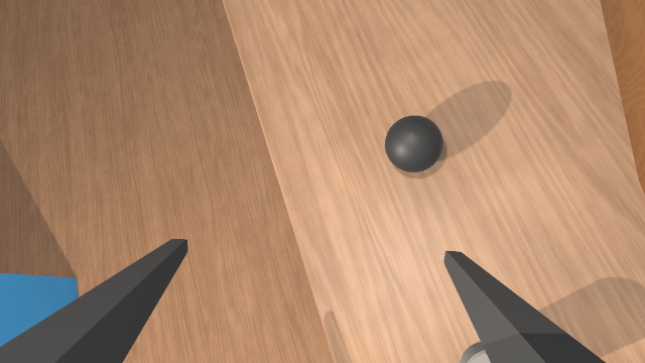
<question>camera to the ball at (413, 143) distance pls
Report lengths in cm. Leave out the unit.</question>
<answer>25</answer>
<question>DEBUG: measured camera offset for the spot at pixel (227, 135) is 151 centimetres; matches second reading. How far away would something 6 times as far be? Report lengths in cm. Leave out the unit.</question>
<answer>906</answer>
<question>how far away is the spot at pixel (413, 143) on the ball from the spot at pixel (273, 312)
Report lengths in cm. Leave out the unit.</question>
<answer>112</answer>
